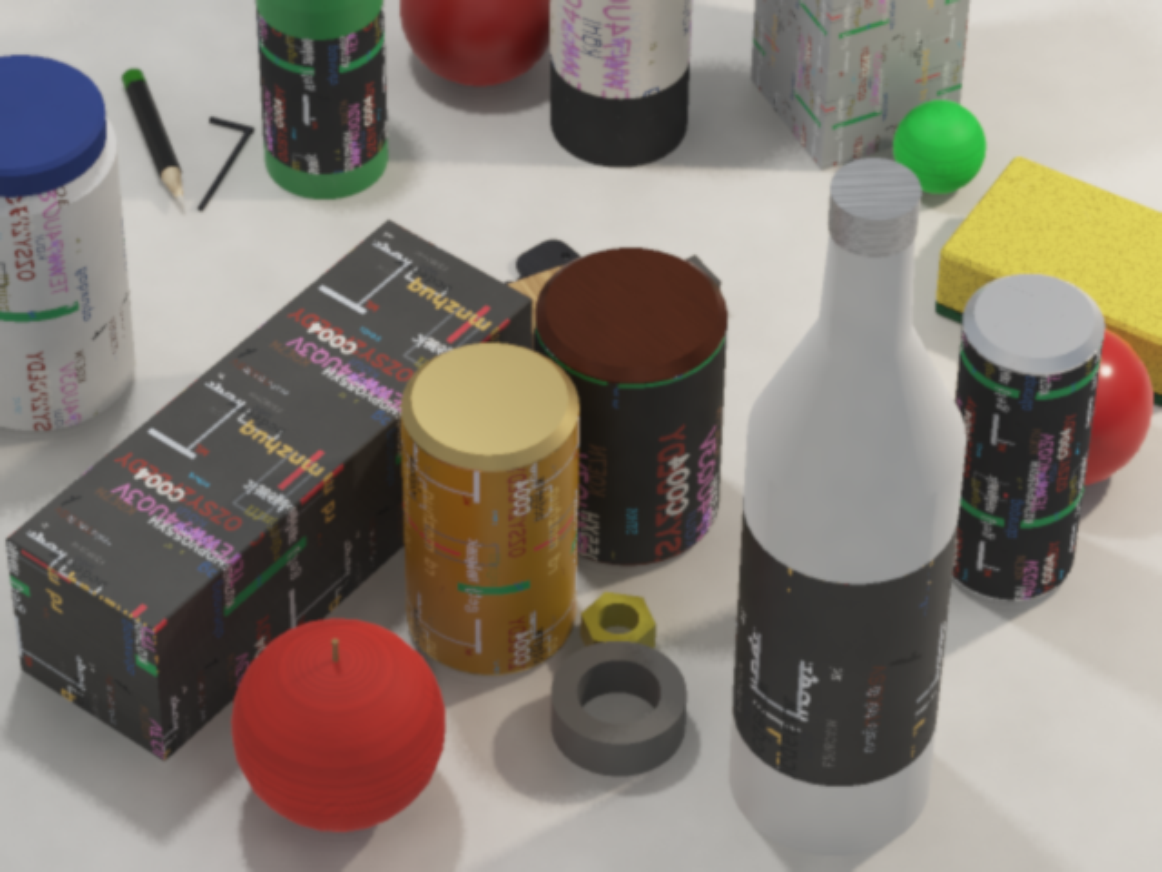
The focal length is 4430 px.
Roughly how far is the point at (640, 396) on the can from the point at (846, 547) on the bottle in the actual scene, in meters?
0.17 metres

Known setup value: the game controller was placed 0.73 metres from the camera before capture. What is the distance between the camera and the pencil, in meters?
1.91 metres

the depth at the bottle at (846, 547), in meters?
1.52 metres

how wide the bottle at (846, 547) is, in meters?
0.07 metres

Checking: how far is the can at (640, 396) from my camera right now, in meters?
1.67 metres

